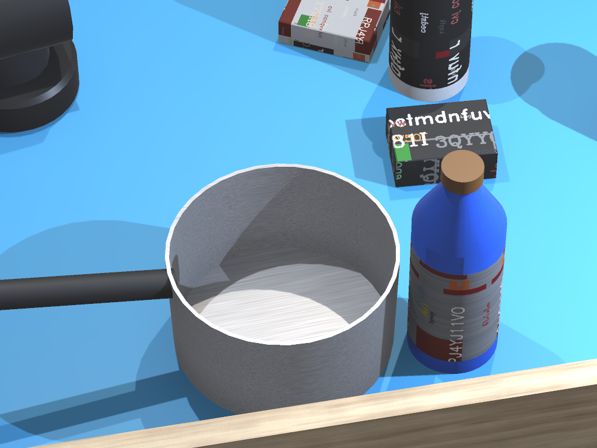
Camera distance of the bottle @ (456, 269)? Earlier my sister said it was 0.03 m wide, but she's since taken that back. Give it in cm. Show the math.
Actual size ≈ 6.7 cm
Edge pixels: (410, 259), (503, 264)
Apparent size = √((503 - 410)² + (264 - 259)²) = 93 px
Focal length ≈ 2780 px
Distance = focal length · actual size / apparent size = 2780 · 6.7 / 93 = 200.3 cm
